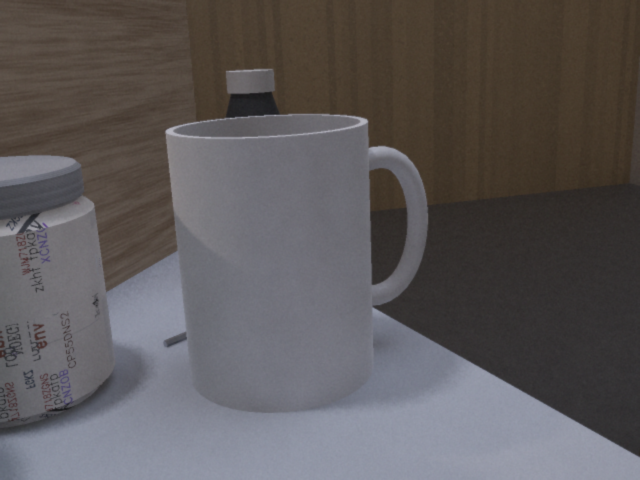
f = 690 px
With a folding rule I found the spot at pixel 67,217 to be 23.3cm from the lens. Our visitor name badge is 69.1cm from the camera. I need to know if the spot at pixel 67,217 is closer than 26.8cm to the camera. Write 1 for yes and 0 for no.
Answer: 1
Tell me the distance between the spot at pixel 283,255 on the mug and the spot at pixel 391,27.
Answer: 338.6cm
